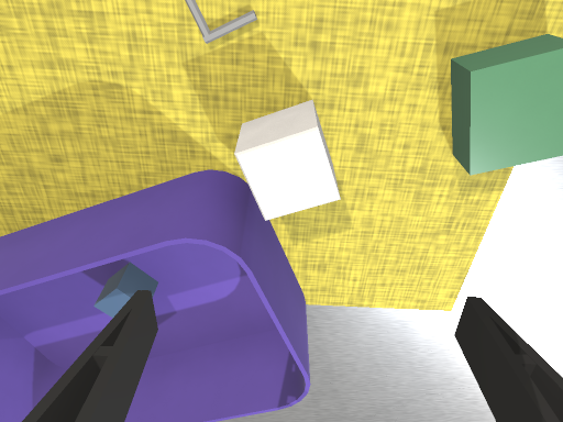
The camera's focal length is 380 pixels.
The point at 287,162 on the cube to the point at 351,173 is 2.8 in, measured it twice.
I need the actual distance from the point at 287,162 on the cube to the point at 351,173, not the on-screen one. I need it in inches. 2.8 in
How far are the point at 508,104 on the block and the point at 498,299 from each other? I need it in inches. 7.6 in
